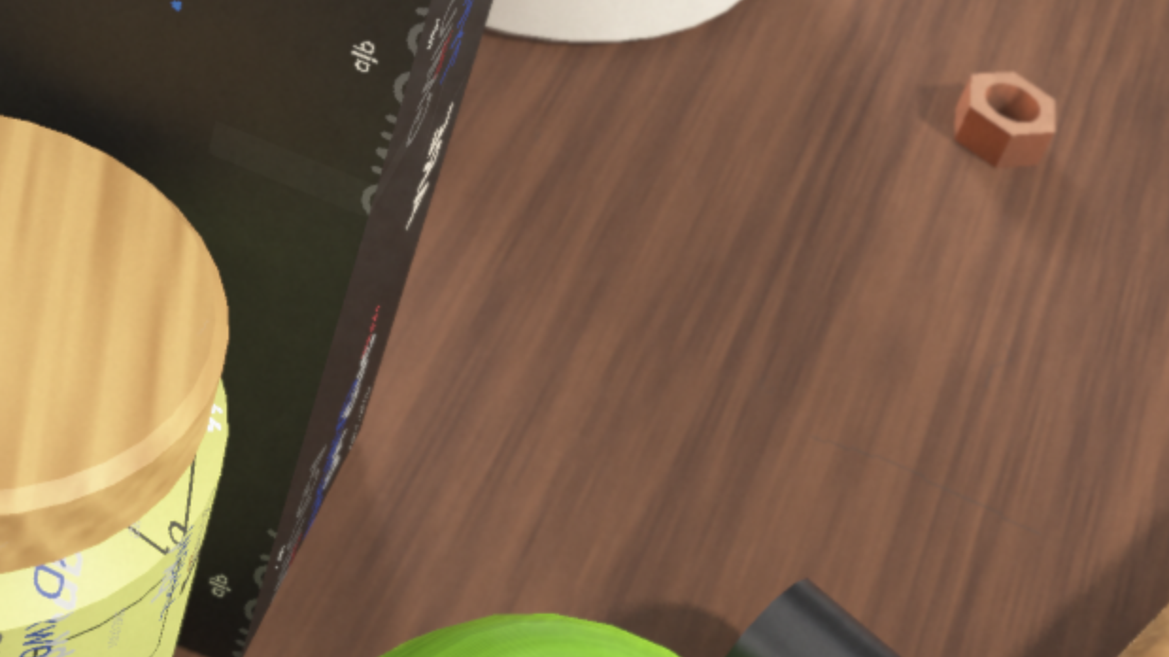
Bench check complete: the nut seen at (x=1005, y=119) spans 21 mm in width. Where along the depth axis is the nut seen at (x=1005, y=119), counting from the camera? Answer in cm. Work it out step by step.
Actual size = 2.1 cm (given)
Endpoints: (961, 98), (1049, 142)
Size in the image = √((1049 − 961)² + (142 − 98)²) = 98 px
Focal length ≈ 2570 px
Depth = focal length × actual size ÷ size in the image = 2570 × 2.1 ÷ 98 = 55.1 cm
